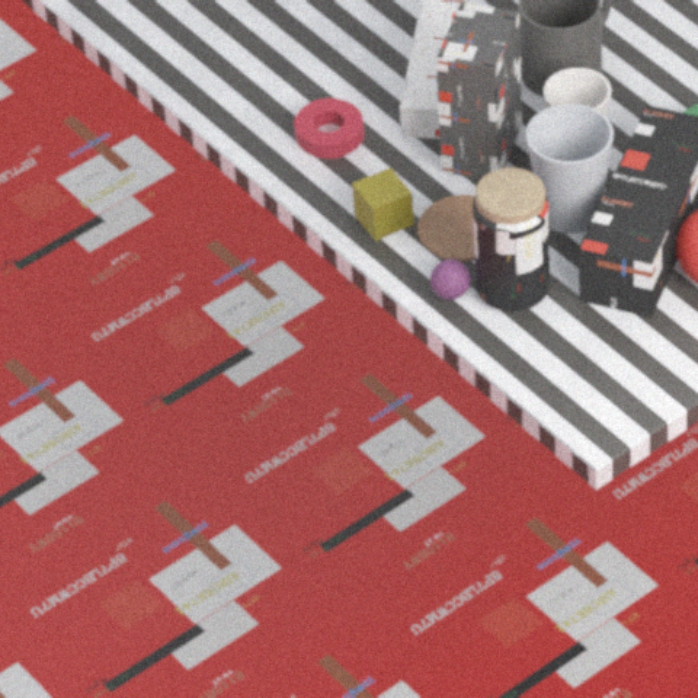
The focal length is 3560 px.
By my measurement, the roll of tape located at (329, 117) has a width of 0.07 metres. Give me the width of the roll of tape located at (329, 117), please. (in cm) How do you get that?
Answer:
Real size ≈ 7.0 cm (given)
Answer: 7.0 cm
